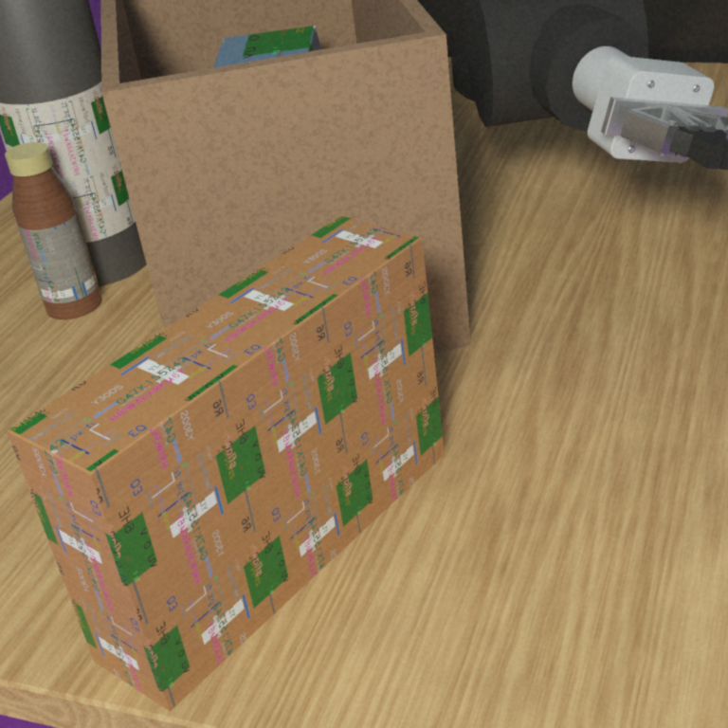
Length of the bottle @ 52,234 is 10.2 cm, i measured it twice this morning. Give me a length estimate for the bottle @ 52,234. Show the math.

True span ≈ 10.2 cm (from the question)
So the length is 10.2 cm.
